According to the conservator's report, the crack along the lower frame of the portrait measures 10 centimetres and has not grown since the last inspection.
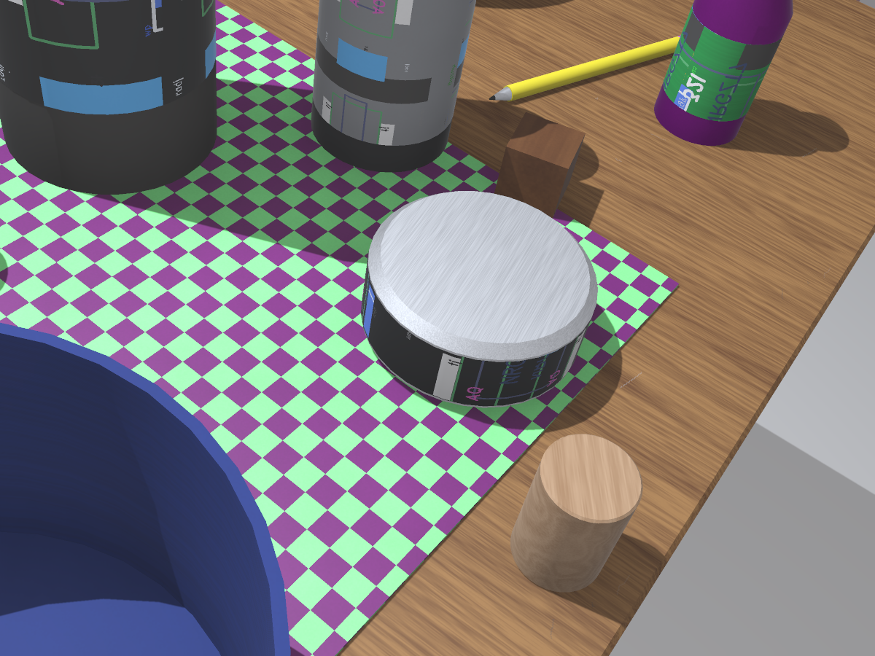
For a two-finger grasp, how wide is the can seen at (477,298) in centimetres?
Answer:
8.1
